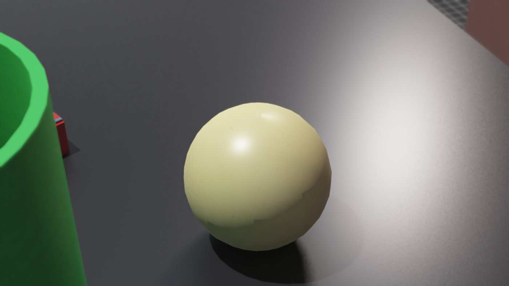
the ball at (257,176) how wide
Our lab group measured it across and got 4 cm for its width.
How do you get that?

Real span ≈ 4.0 cm (from the question)
Answer: 4.0 cm
